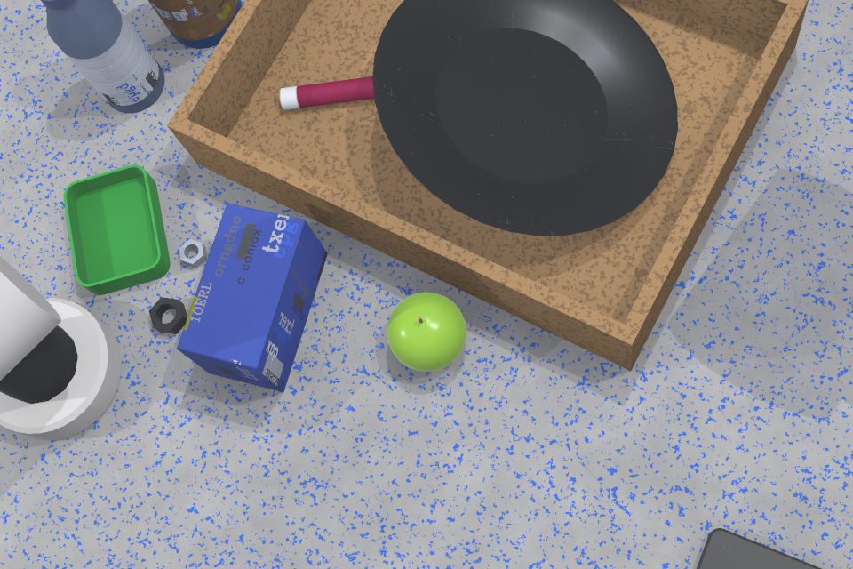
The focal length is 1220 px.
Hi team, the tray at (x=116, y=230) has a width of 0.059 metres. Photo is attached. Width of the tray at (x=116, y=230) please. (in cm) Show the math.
Physical size: about 5.9 cm (from the question)
So the width is 5.9 cm.
